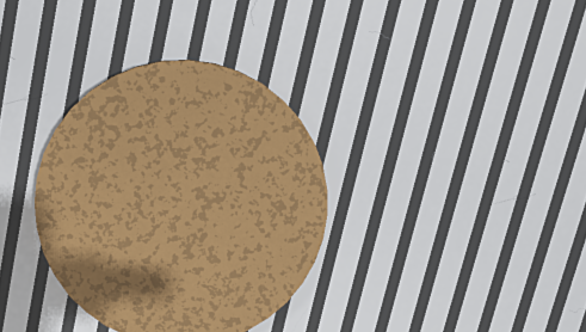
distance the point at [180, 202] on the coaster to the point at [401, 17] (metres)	0.087
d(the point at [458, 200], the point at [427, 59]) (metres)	0.046
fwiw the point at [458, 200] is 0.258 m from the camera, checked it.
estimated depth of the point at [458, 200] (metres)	0.258
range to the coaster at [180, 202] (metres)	0.243
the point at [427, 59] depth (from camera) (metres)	0.249
